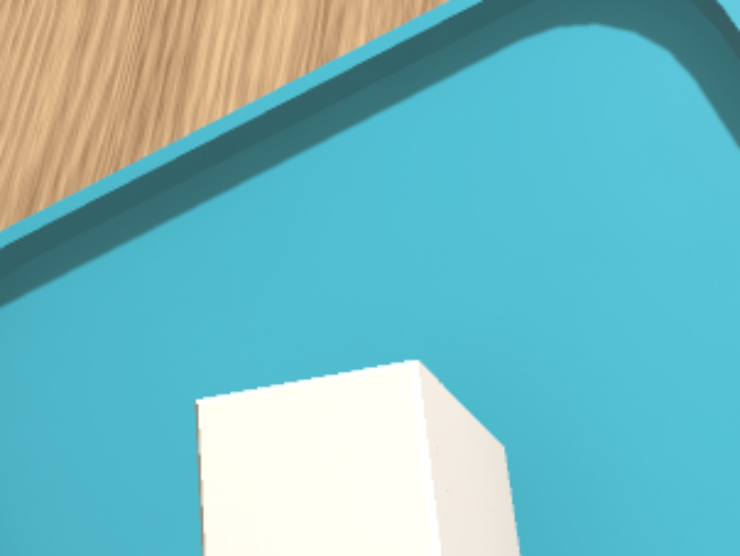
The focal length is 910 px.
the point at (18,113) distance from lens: 258 millimetres
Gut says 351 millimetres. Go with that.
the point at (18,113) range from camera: 258 millimetres
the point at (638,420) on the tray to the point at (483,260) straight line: 50 millimetres
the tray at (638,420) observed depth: 183 millimetres
